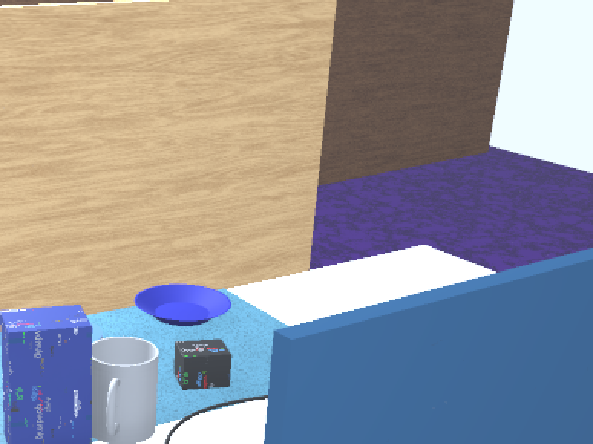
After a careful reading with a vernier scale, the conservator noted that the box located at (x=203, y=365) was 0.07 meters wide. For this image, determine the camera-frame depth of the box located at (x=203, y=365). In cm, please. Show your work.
True span = 7.0 cm (your figure)
Opposite edges: (175, 366), (230, 362)
Span in the image = √((230 - 175)² + (366 - 362)²) = 55 px
Focal length ≈ 1030 px
Distance = focal length · true span / span in the image = 1030 · 7.0 / 55 = 131.1 cm
